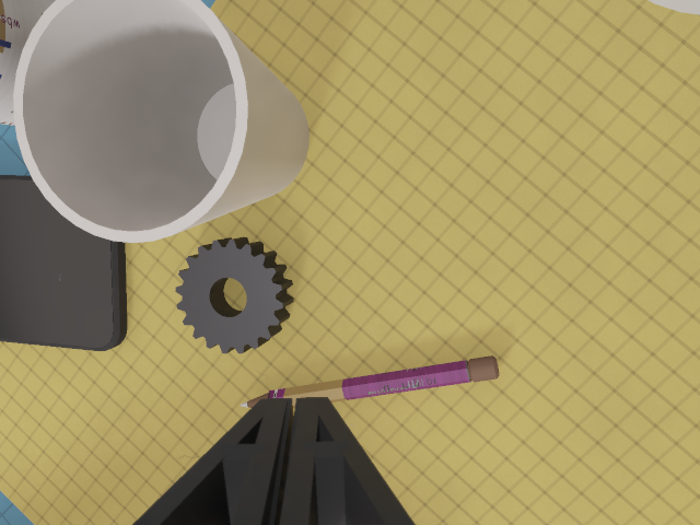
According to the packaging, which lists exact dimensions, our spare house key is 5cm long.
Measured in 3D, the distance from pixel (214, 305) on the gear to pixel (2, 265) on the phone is 10cm.
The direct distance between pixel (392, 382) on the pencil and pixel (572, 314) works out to 7cm.
